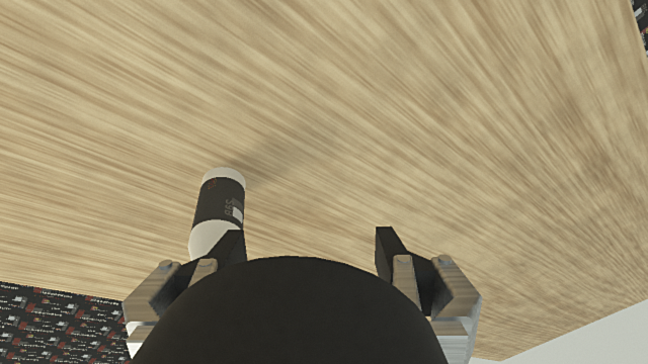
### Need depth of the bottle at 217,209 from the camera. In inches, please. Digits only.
9.6

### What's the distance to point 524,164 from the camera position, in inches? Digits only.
14.1

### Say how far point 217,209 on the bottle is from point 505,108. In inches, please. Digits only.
11.7

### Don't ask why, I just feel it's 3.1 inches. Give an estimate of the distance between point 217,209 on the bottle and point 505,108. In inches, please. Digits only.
11.7

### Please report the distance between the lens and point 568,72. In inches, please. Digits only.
11.1

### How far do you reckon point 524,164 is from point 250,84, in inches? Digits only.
13.2

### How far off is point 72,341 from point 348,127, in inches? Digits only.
111.1

